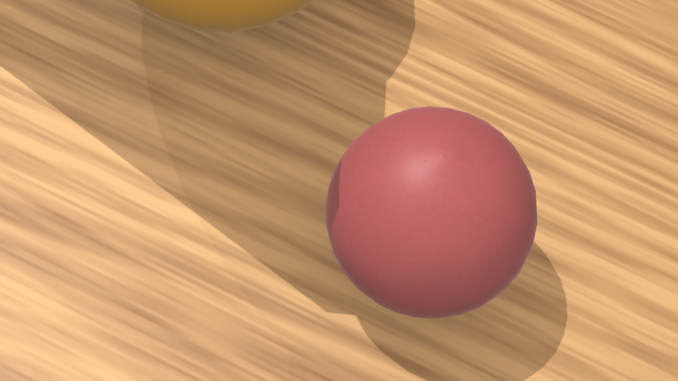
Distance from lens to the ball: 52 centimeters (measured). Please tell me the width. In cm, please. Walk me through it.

Distance from the camera = 52.0 cm (given)
Opposite edges: (356, 287), (506, 138)
Size in pixels = √((506 - 356)² + (287 - 138)²) = 211 px
Focal length ≈ 1810 px
Physical size = distance from the camera · size in pixels / focal length = 52.0 · 211 / 1810 = 6.1 cm
